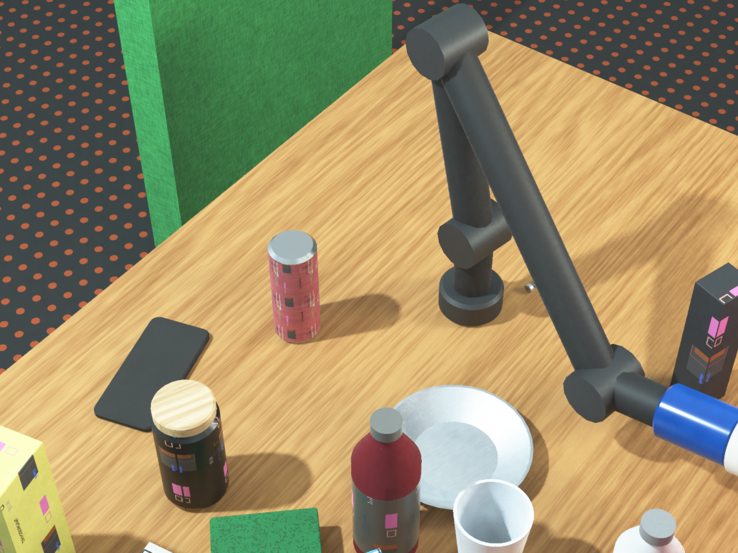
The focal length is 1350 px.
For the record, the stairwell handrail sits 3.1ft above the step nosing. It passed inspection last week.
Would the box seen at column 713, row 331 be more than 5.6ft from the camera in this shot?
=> no
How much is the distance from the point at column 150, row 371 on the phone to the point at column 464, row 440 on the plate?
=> about 1.2ft
